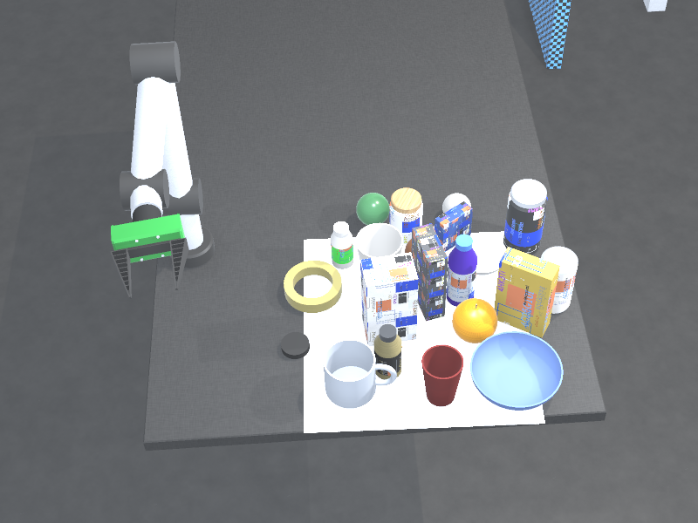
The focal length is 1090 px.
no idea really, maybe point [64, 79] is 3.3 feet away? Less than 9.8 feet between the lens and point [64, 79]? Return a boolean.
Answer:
false
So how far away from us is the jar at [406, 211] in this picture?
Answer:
Roughly 6.8 feet.
